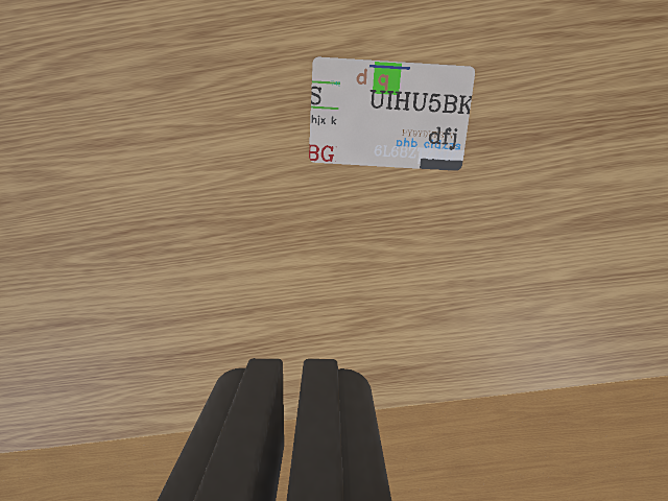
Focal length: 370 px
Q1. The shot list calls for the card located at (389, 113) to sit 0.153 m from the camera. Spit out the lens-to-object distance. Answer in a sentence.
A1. The camera depth at the card located at (389, 113) is 0.203 m.

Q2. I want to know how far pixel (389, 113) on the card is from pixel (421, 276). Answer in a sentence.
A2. Taking depth into account, pixel (389, 113) on the card and pixel (421, 276) are 0.096 m apart.

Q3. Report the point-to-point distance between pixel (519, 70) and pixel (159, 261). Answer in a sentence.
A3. The direct distance between pixel (519, 70) and pixel (159, 261) works out to 0.229 m.

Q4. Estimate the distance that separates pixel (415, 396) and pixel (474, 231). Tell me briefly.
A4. Between pixel (415, 396) and pixel (474, 231), the distance is 0.114 m.

